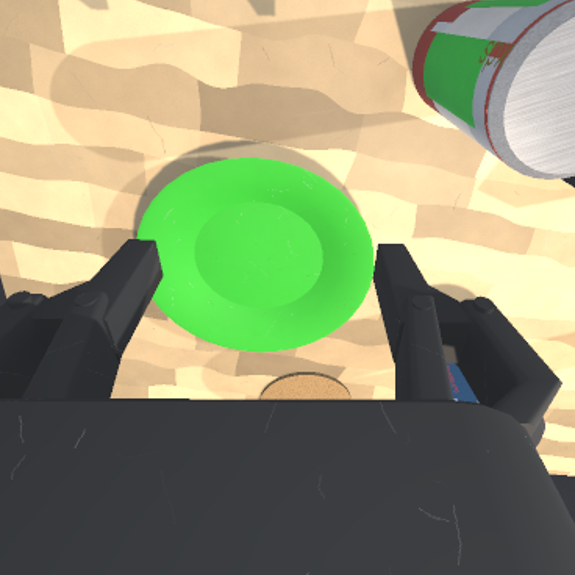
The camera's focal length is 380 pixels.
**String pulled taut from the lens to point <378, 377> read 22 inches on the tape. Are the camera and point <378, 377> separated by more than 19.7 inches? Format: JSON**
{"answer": true}

